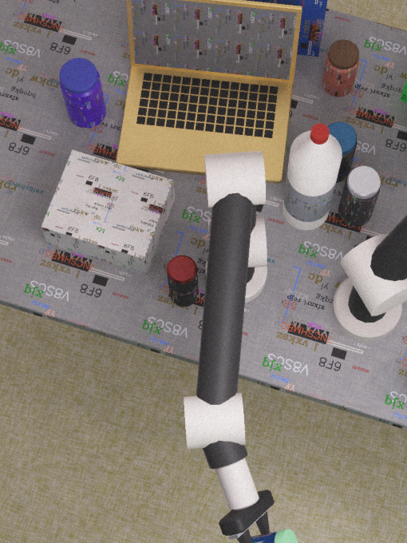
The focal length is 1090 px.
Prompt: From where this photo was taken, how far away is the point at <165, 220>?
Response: About 2 m.

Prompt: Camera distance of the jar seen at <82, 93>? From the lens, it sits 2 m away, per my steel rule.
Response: Using the given value, 2 m.

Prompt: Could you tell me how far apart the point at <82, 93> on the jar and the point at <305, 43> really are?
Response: It comes to 0.5 m.

